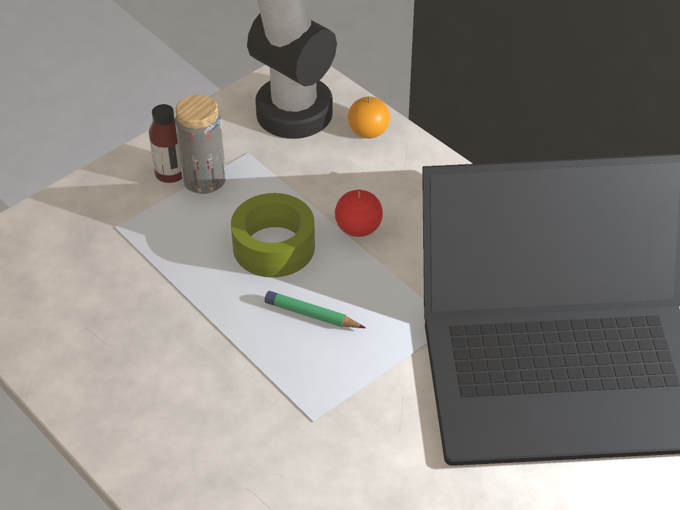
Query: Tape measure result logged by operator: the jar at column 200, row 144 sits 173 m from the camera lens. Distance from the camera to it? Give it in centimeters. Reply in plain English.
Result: Roughly 173 cm. The 173 m figure must have the wrong number or unit.
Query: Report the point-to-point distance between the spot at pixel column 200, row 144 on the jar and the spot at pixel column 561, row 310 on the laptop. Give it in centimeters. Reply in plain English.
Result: 53 cm or so.
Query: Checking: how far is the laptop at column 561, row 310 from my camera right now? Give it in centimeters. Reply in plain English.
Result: Its depth is about 164 cm.
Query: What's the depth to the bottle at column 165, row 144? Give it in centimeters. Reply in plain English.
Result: Roughly 177 cm.
